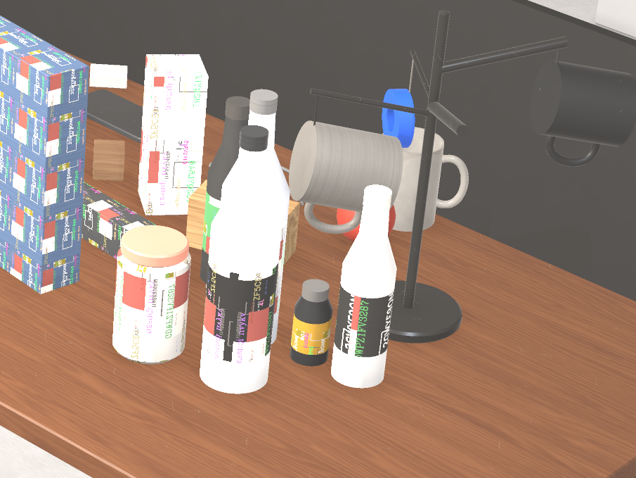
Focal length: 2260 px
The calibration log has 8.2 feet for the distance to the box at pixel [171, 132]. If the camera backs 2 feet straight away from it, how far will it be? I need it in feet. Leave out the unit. 10.2
